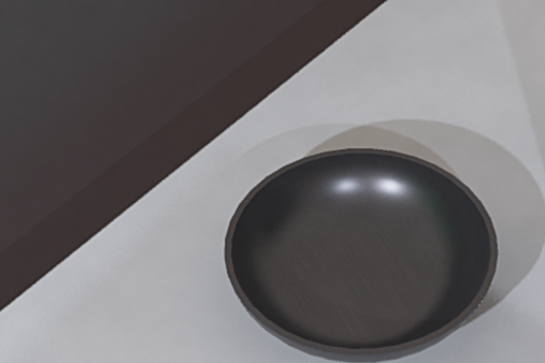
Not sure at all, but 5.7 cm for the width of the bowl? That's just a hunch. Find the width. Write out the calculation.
Distance ≈ 69.2 cm
Opposite edges: (224, 255), (497, 255)
Span in the image = 497 − 224 = 273 px
Focal length ≈ 1670 px
True span = distance × span in the image / focal length = 69.2 × 273 / 1670 = 11.3 cm
